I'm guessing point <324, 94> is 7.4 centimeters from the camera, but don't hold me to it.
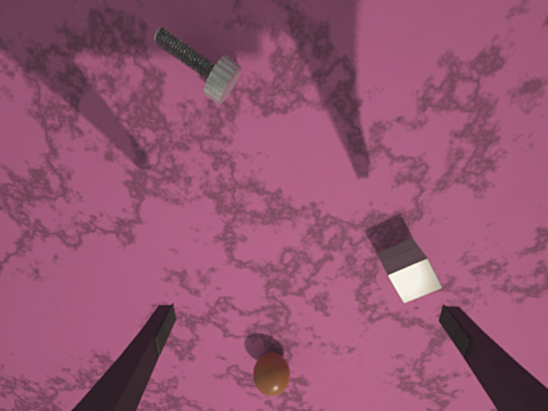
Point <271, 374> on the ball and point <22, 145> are 19.8 centimeters apart.
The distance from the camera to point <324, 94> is 13.6 centimeters.
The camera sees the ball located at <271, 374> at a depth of 18.4 centimeters.
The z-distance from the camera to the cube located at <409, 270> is 14.6 centimeters.
